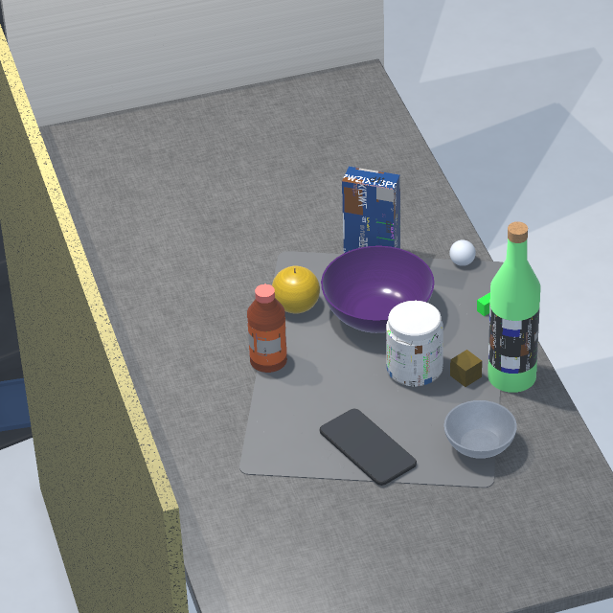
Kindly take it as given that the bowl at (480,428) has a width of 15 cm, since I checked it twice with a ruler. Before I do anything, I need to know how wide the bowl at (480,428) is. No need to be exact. 15 cm
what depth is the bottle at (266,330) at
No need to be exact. Around 511 cm
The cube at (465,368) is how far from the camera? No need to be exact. Around 513 cm
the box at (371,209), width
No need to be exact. Around 13 cm
